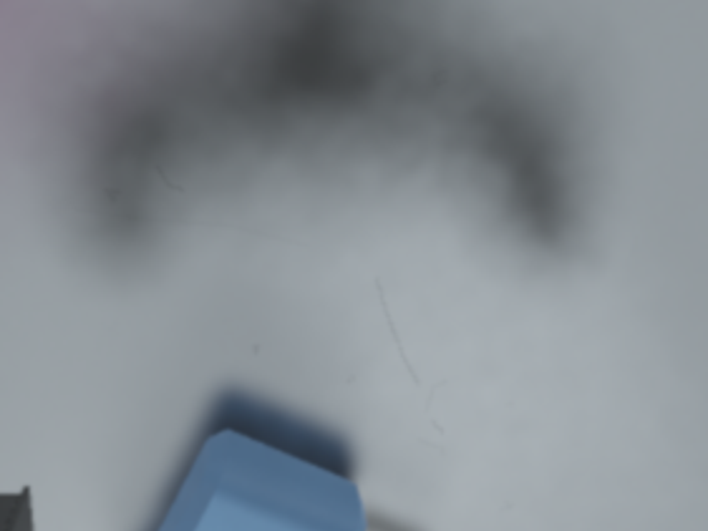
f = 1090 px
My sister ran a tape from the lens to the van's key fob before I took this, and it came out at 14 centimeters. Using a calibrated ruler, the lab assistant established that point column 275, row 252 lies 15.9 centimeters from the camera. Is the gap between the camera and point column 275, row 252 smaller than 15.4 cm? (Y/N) N.
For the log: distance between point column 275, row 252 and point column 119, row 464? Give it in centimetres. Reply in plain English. It comes to 4.3 cm.
